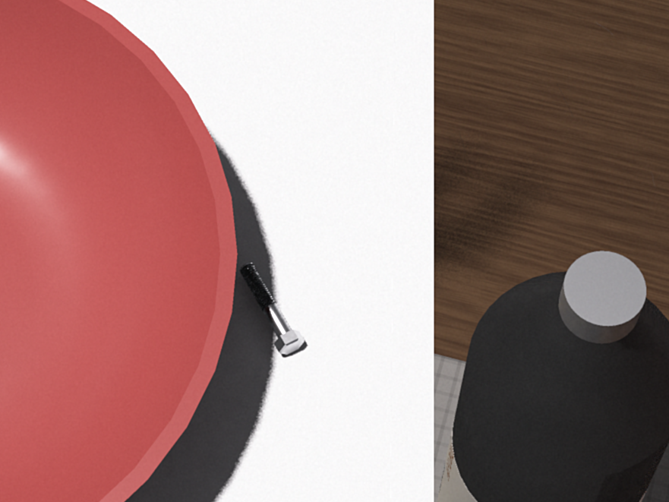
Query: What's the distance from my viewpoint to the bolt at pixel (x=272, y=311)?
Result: 39.4 cm
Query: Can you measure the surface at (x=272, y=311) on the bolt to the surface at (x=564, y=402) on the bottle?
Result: 42.3 cm
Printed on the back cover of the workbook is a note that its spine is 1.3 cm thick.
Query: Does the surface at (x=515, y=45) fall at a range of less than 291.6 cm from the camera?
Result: yes
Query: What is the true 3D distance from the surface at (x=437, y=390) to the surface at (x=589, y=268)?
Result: 32.5 cm
